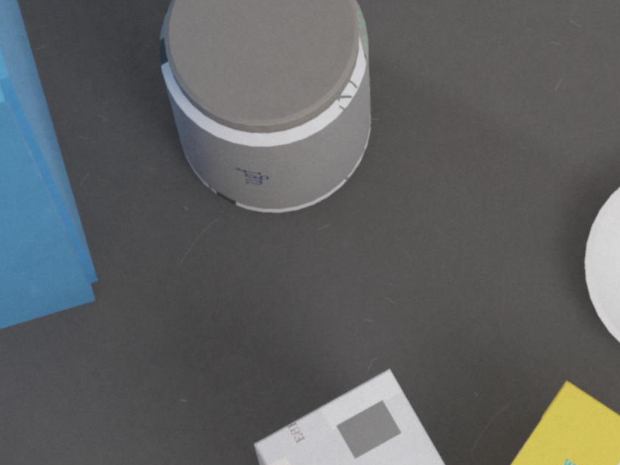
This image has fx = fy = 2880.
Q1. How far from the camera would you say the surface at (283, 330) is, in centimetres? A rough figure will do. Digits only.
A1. 130

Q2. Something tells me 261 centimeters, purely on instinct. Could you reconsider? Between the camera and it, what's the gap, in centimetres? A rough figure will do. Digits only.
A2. 130

